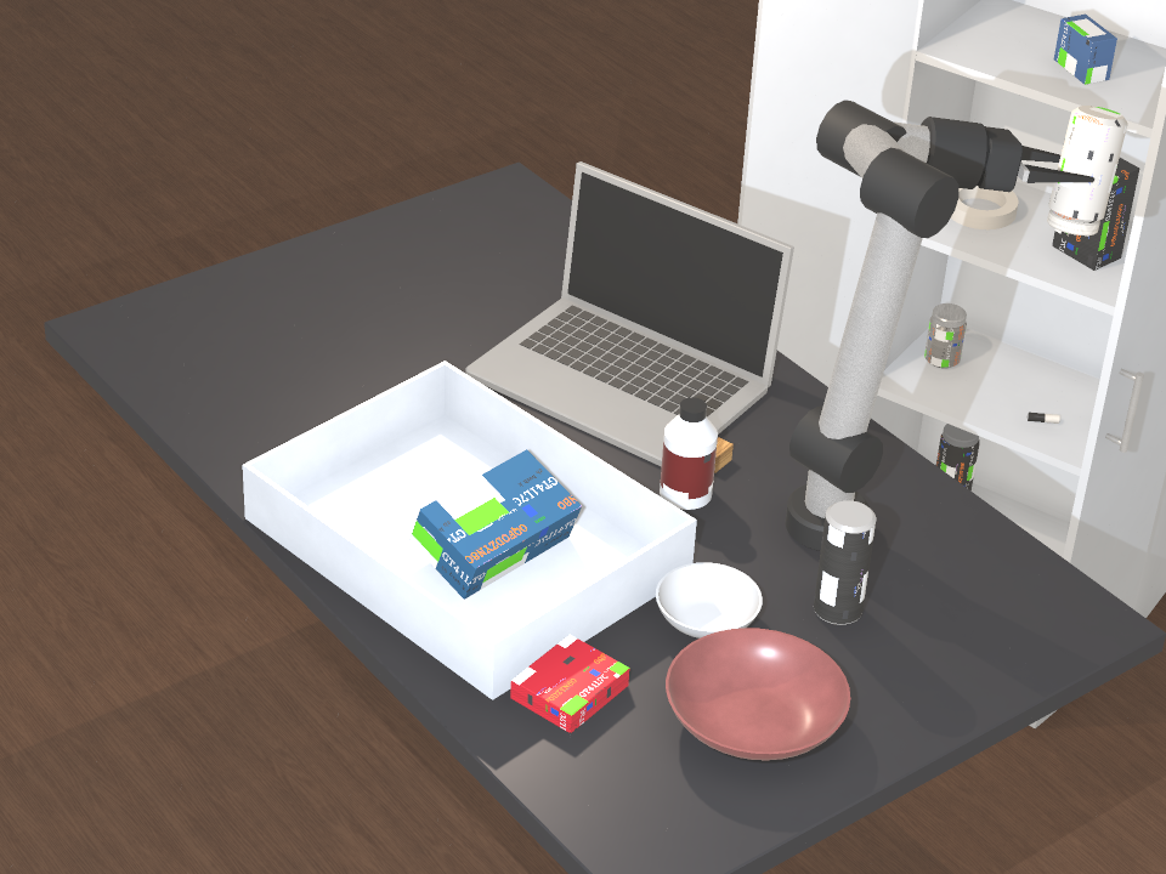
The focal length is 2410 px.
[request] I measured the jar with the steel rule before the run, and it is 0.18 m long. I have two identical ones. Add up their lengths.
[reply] 0.36 m
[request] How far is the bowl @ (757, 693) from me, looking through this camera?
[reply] roughly 3.1 m
